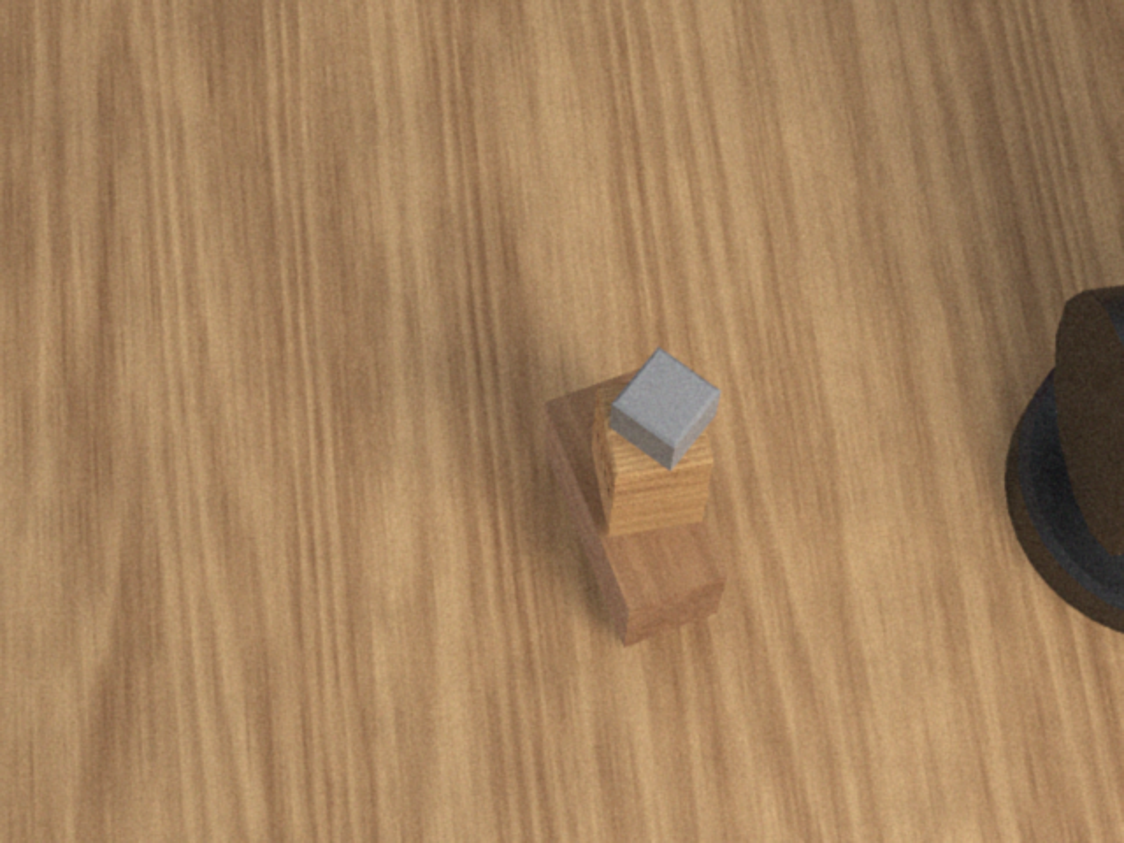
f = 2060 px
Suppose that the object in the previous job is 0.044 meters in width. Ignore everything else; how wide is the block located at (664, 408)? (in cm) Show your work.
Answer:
Distance ≈ 73.0 cm
Endpoints: (629, 382), (700, 434)
Size in the image = √((700 − 629)² + (434 − 382)²) = 88 px
Physical size = distance × size in the image / focal length = 73.0 × 88 / 2060 = 3.1 cm
